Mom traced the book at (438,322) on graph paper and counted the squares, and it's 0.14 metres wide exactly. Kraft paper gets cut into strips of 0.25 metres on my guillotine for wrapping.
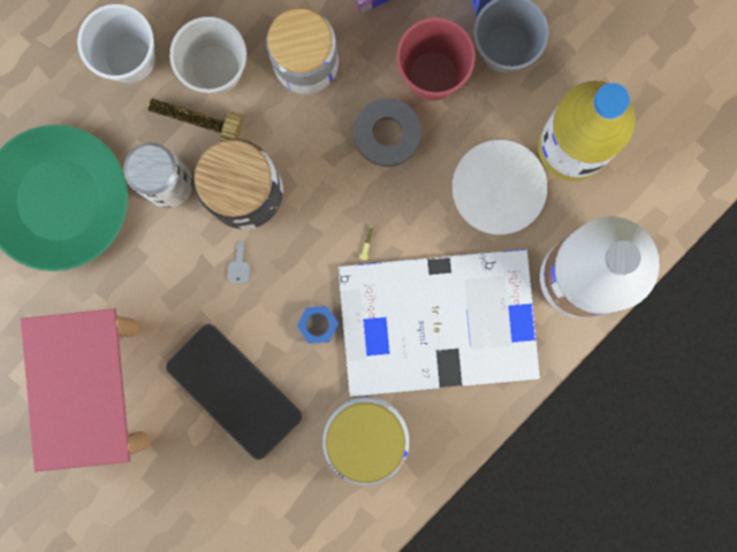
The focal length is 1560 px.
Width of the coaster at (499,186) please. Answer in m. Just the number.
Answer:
0.1
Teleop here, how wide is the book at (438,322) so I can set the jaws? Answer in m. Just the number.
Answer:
0.14
